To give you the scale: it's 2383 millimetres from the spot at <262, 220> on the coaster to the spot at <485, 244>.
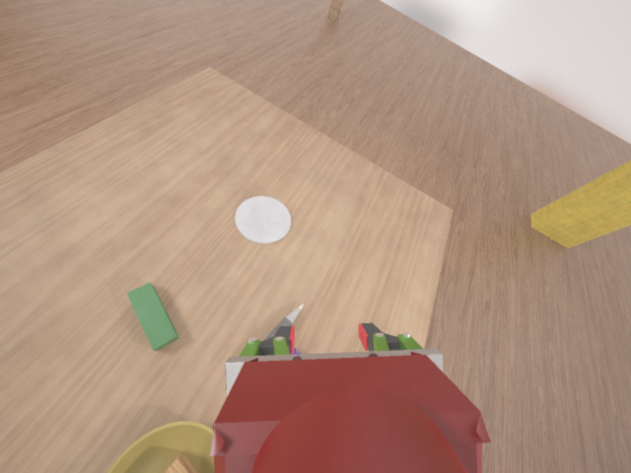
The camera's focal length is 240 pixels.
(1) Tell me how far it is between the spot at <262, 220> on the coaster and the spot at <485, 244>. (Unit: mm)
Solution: 2383 millimetres
